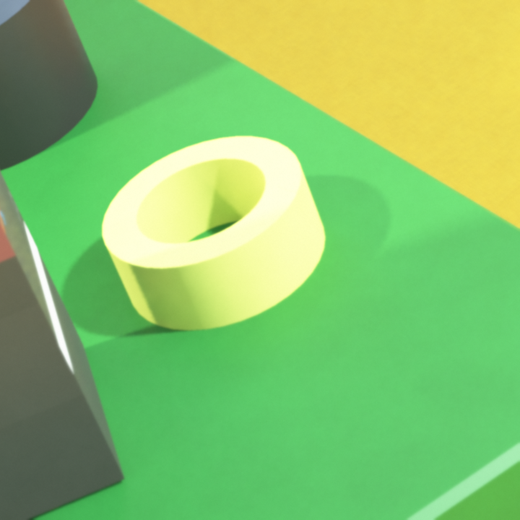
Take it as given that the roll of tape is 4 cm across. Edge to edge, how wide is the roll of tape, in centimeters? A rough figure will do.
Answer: 4 cm
